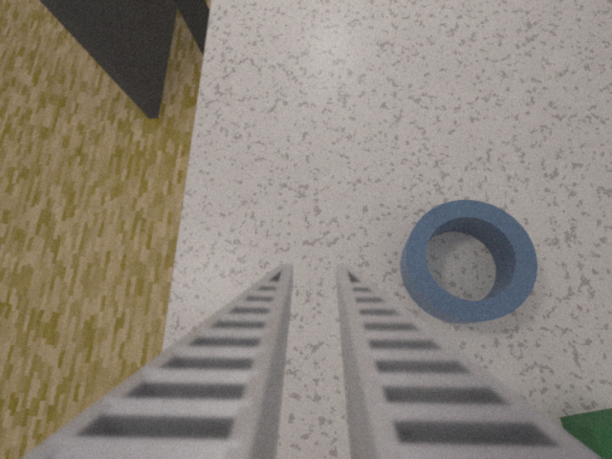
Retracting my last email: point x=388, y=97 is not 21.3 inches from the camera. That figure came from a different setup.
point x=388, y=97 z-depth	17.2 inches.
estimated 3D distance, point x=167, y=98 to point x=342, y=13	52 inches.
